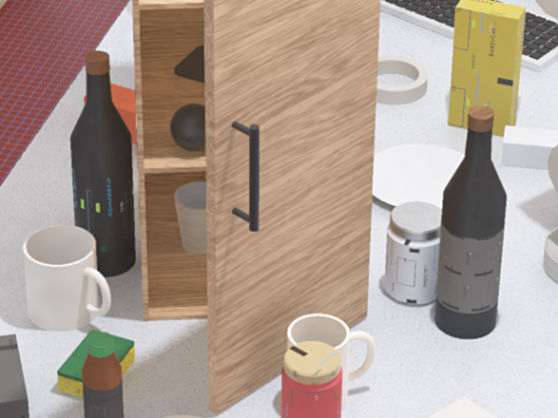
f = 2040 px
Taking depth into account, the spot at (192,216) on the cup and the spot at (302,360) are 0.4 m apart.
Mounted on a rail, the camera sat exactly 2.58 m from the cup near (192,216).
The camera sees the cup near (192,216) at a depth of 2.58 m.
